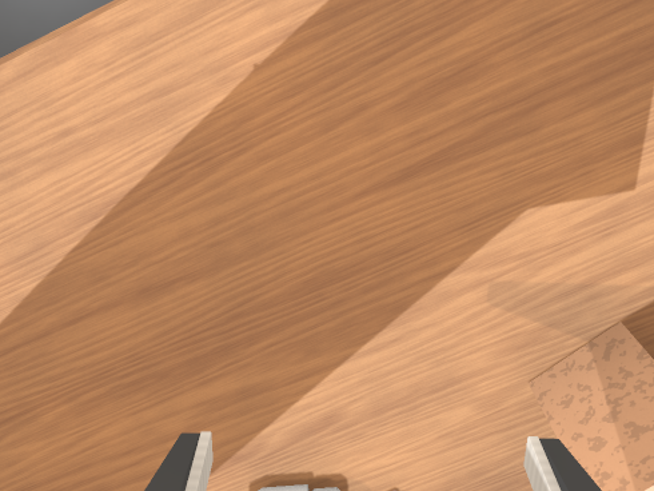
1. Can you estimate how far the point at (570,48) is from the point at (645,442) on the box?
128 mm.
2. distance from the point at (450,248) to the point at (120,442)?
153 mm.
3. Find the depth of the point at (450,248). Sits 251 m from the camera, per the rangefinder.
Roughly 251 mm. The 251 m figure must have the wrong number or unit.
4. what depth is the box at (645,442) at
219 mm.
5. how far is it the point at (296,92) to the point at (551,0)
87 mm.
